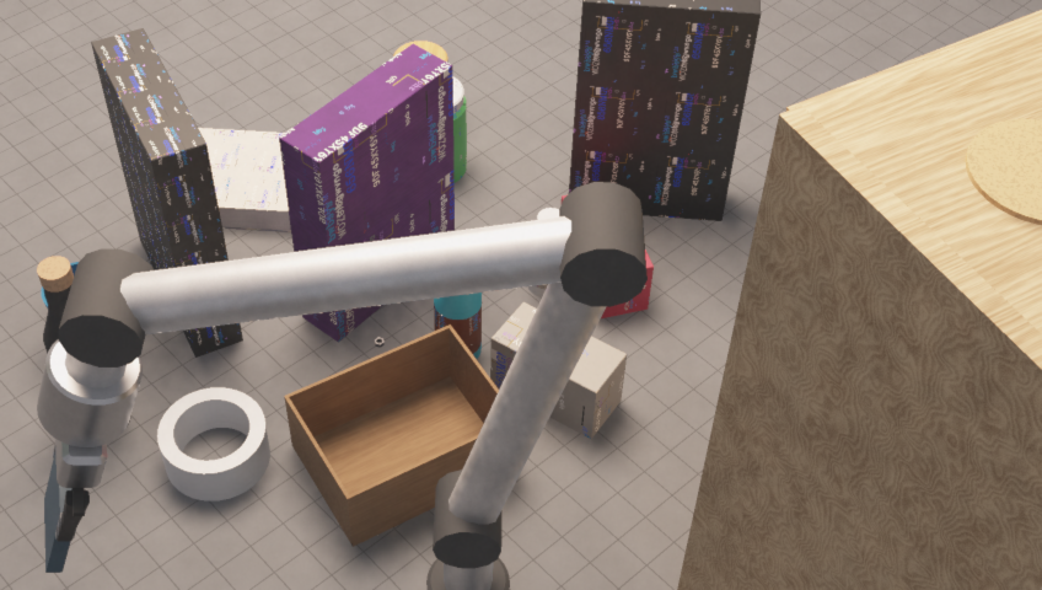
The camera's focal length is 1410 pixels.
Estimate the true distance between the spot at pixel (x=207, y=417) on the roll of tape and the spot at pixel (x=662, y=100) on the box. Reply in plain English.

The 3D distance between the spot at pixel (x=207, y=417) on the roll of tape and the spot at pixel (x=662, y=100) on the box comes to 2 feet.

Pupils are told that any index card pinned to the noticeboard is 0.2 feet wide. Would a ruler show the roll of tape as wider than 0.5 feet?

no

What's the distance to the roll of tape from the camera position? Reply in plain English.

The z-distance from the camera to the roll of tape is 4.8 feet.

